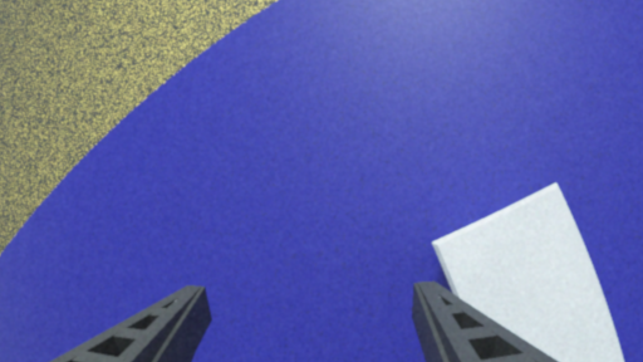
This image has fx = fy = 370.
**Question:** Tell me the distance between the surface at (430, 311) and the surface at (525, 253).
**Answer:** about 36 mm

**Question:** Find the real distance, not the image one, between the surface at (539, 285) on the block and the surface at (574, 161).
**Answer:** about 71 mm

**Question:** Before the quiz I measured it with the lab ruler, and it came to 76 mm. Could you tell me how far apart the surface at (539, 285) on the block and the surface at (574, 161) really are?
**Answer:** 76 mm

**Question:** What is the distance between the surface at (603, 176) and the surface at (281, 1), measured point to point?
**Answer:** about 203 mm

